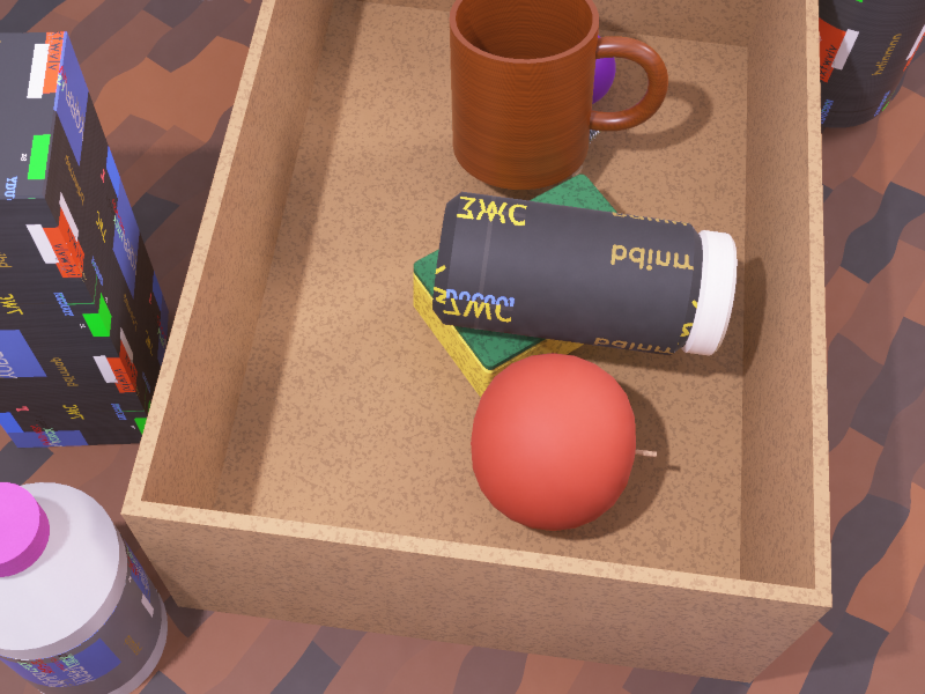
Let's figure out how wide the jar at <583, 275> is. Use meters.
0.059

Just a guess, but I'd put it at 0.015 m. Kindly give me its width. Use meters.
0.059

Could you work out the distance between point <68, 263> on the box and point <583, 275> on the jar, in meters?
0.213

